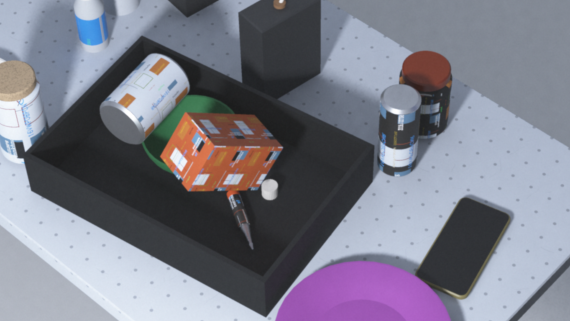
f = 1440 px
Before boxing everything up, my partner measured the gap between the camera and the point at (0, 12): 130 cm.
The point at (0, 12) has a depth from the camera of 130 cm.
